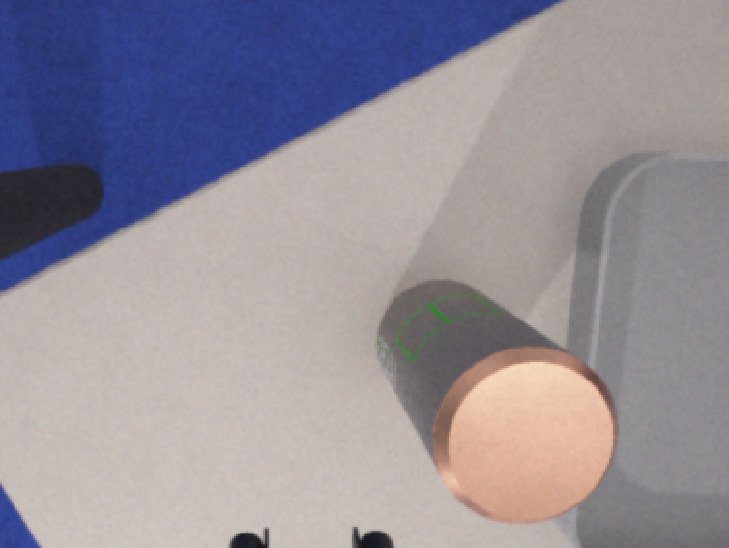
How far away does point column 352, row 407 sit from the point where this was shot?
368 millimeters
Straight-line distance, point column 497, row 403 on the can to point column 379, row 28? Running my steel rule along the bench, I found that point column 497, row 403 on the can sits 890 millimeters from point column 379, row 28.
890 millimeters
